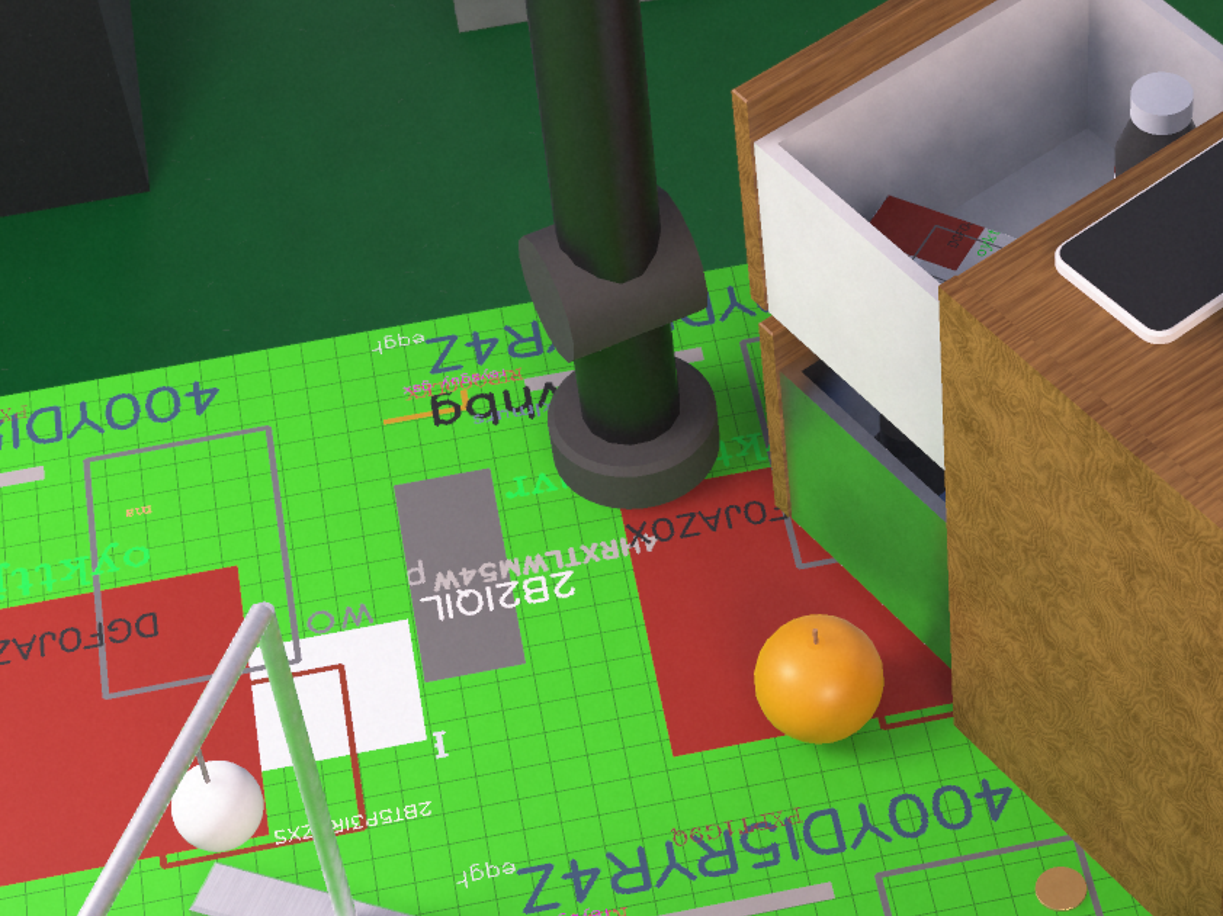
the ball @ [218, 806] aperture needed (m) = 0.04
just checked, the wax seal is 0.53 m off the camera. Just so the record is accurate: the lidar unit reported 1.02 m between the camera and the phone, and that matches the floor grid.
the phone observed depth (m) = 1.02
